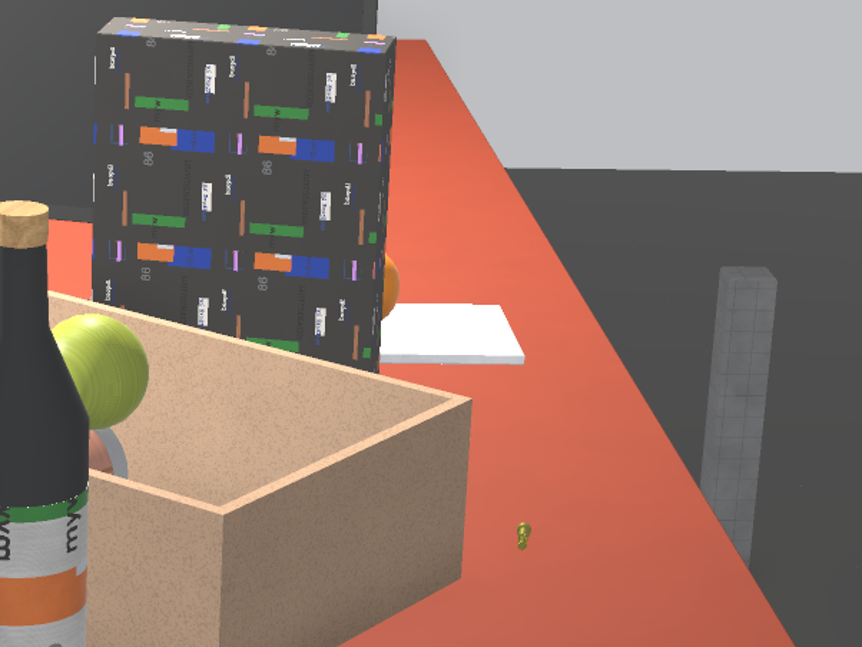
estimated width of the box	0.2 meters
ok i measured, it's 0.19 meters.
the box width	0.19 meters
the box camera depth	1.9 meters
